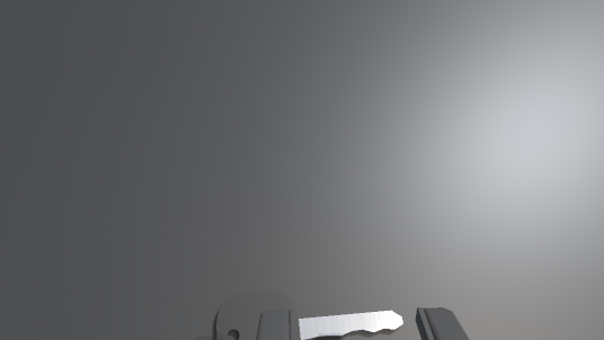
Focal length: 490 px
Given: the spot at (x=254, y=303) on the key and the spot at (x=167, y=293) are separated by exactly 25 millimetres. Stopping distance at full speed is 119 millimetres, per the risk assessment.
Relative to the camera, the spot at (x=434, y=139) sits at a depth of 160 millimetres.
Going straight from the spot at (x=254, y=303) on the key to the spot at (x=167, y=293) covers 25 millimetres.
